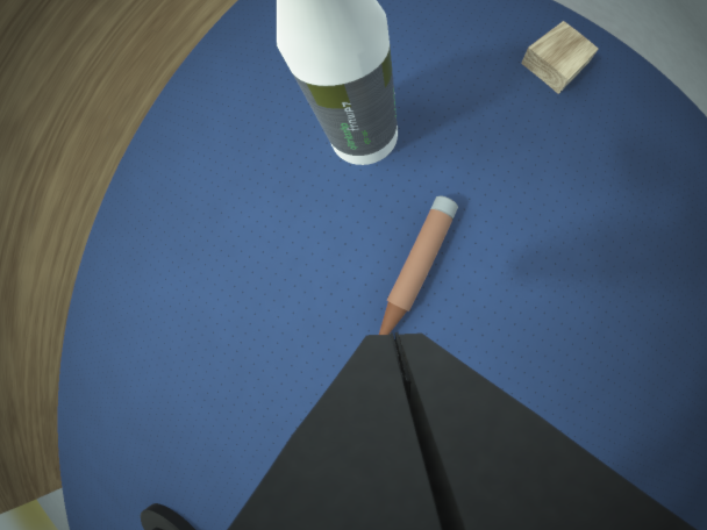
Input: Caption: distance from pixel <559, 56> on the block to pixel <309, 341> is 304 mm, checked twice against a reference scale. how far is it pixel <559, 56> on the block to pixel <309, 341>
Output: 304 mm
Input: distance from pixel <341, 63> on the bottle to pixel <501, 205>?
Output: 143 mm
